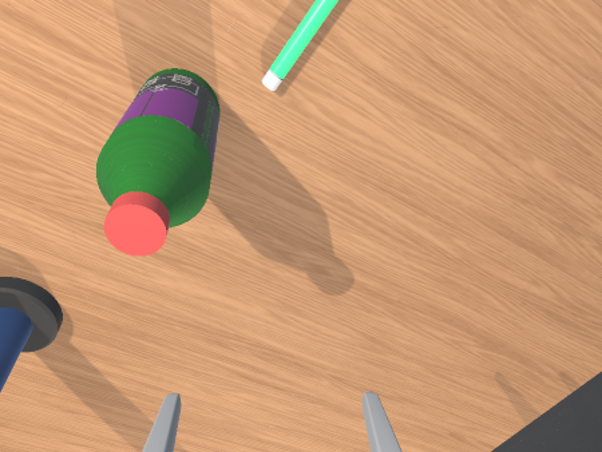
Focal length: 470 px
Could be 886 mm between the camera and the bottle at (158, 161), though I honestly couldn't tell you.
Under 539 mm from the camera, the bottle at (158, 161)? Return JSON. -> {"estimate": true}
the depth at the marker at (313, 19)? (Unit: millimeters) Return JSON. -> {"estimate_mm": 348}
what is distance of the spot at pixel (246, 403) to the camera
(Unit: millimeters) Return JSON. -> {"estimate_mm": 581}
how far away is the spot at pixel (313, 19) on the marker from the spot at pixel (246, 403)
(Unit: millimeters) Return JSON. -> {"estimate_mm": 447}
